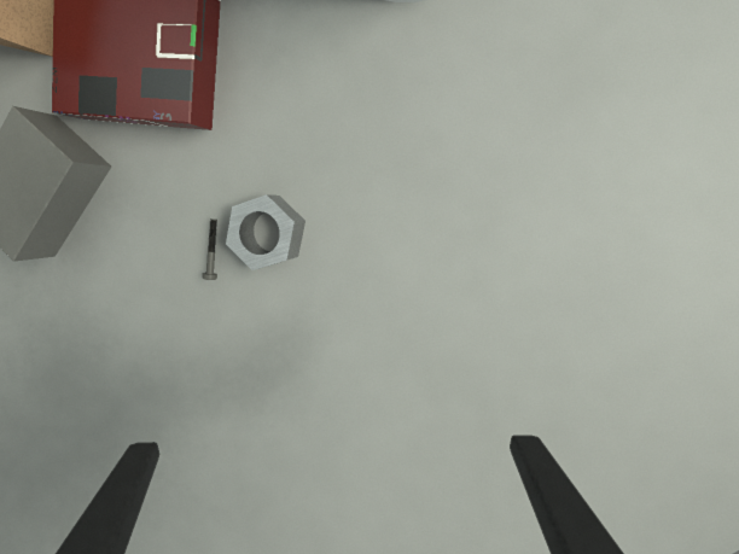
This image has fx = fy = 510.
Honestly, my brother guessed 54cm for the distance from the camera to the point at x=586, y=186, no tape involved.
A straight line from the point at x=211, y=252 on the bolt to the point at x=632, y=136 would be 20cm long.
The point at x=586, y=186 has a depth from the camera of 22cm.
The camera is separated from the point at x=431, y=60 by 23cm.
